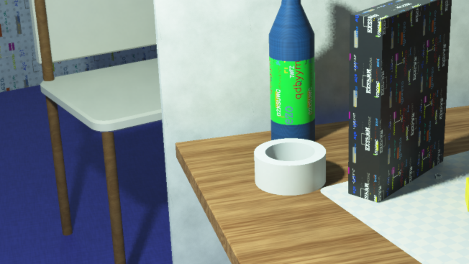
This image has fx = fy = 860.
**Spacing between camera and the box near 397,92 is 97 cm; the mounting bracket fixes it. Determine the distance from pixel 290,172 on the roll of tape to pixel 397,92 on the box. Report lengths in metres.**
0.15

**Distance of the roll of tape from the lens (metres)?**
1

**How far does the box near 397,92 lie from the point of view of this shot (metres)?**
0.97

